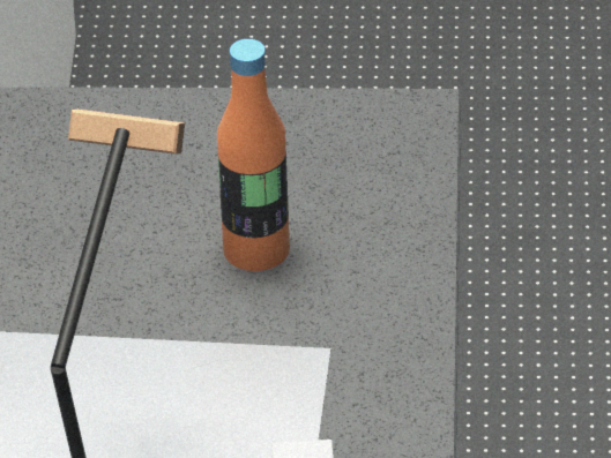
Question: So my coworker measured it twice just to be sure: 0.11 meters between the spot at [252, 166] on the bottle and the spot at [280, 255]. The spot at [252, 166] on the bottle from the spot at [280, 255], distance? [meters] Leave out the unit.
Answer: 0.11

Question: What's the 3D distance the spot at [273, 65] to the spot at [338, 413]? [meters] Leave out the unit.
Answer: 1.69

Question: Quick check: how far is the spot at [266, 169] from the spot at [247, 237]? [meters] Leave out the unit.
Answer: 0.08

